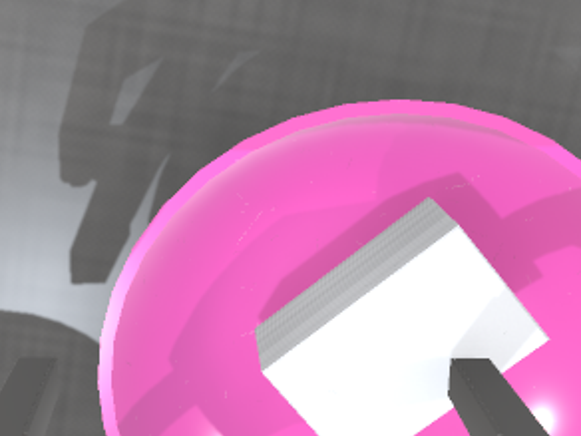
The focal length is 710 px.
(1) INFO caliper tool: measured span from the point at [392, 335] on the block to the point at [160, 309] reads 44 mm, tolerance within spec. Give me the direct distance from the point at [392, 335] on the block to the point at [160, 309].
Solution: 44 mm
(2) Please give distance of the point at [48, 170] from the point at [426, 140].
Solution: Approx. 75 mm
